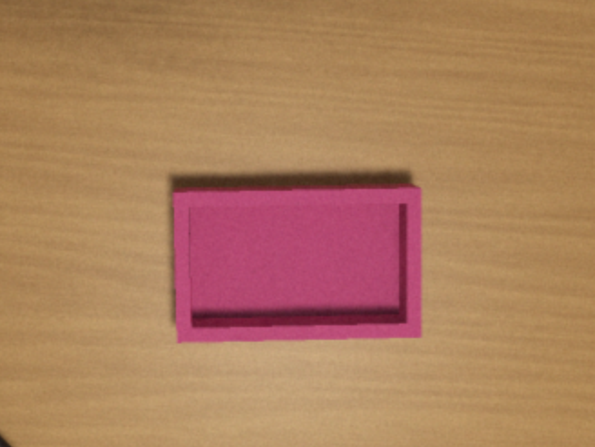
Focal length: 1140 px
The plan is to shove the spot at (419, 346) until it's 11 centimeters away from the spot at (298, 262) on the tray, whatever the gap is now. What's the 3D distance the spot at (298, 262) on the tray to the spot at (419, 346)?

Approximately 6.2 centimeters

